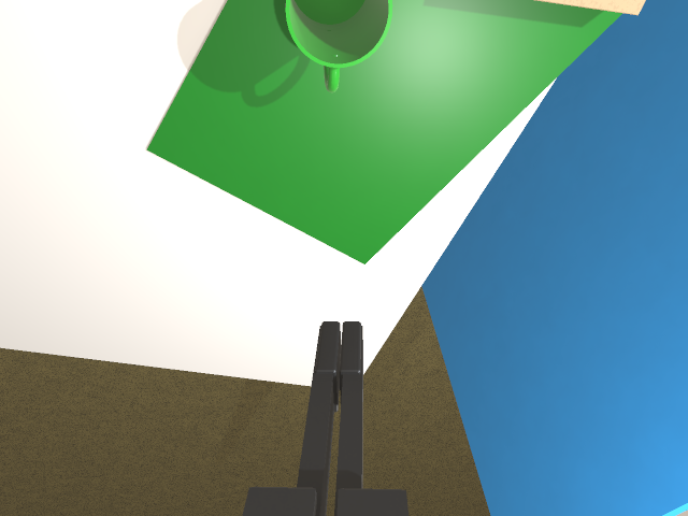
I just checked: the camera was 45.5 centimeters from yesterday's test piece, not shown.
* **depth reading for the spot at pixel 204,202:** 57.4 centimeters
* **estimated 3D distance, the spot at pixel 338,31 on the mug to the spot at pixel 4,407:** 267 centimeters
